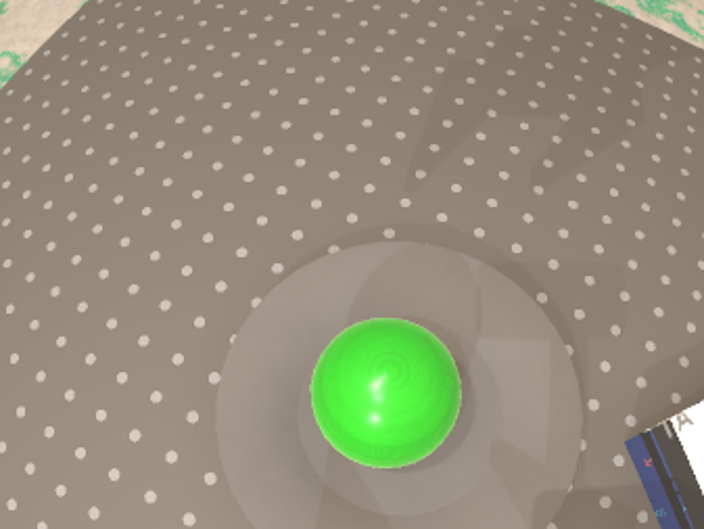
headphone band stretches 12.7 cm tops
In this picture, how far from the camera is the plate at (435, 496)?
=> 26.2 cm
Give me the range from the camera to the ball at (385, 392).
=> 22 cm
